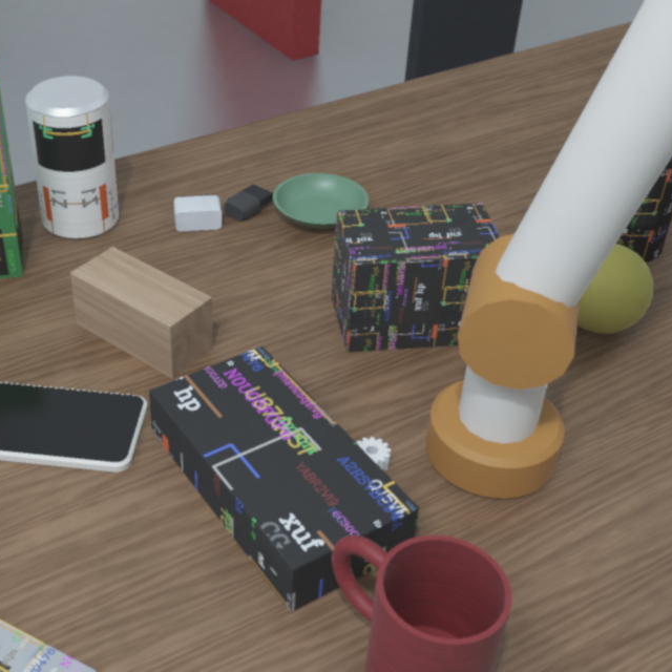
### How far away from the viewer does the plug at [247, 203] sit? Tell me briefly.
It's about 0.905 m away.

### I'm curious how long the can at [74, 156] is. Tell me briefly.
I'd put the can at [74, 156] at 0.132 m.

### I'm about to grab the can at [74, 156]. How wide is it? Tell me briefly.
That'd be about 0.063 m.

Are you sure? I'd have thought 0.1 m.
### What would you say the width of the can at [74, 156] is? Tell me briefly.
Probably around 0.063 m.

